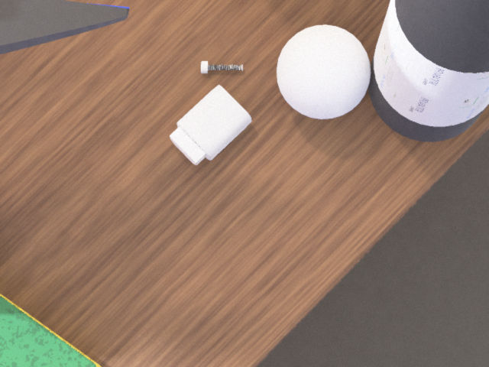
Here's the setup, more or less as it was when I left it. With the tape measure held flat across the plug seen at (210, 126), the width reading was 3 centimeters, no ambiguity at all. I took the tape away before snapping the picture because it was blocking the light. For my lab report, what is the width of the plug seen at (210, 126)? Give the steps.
True size = 3.0 cm, as given
No estimate is needed, so the answer is 3.0 cm.
